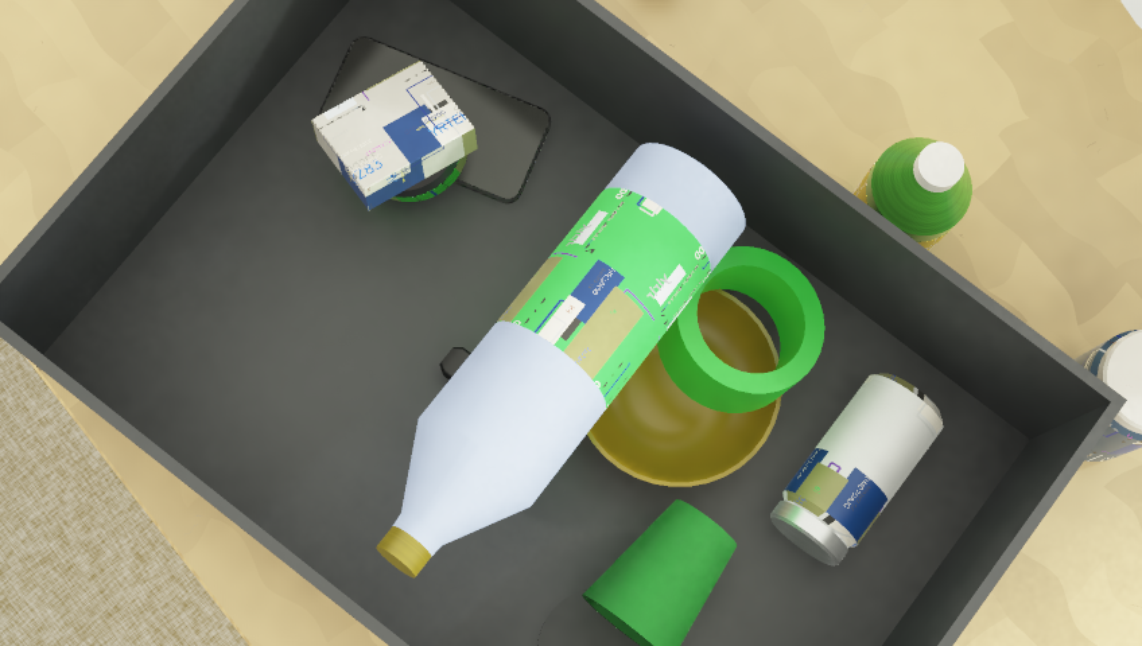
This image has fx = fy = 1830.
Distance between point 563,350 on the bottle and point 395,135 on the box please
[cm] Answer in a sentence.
The distance is about 21.6 cm.

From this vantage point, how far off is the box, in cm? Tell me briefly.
Roughly 122.8 cm from the viewpoint.

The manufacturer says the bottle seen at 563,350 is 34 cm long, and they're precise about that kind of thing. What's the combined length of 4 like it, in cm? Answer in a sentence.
That would be 136 cm.

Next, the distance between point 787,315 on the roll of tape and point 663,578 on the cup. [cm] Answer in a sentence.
I get 21.7 cm.

